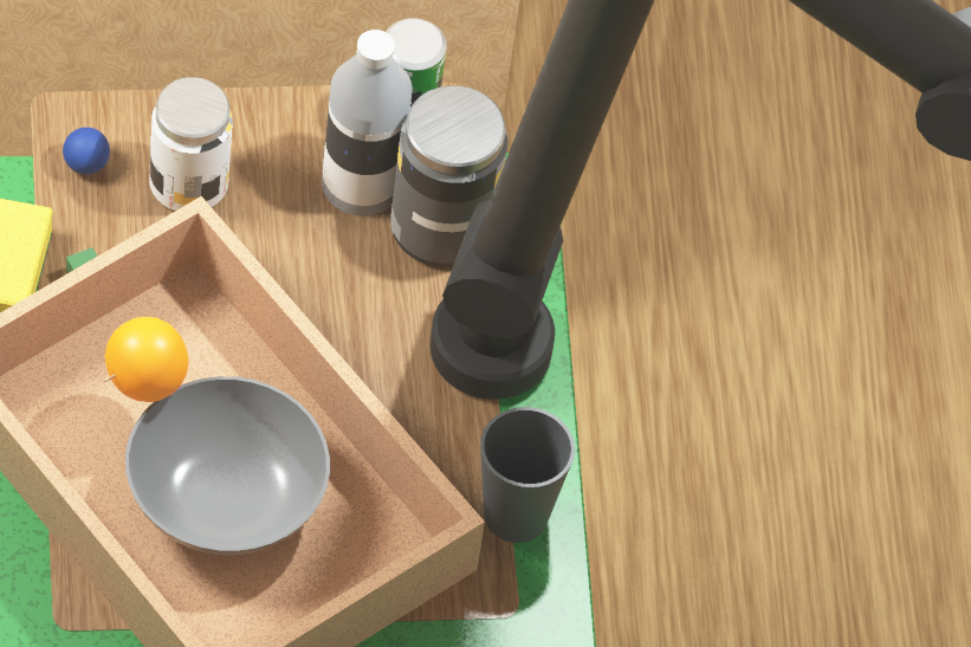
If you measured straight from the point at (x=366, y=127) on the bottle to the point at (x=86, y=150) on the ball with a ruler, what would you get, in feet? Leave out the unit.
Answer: 0.8
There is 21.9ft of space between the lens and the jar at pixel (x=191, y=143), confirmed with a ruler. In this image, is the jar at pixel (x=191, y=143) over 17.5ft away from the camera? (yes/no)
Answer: yes
